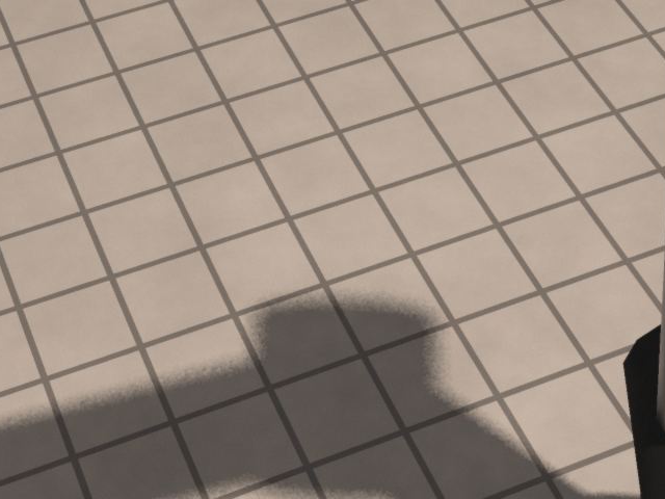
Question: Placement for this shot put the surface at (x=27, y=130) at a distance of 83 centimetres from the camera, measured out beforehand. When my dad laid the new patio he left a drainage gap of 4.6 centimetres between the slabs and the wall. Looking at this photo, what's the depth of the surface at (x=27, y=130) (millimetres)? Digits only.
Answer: 830

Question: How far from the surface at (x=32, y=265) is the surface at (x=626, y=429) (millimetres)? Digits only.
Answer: 302

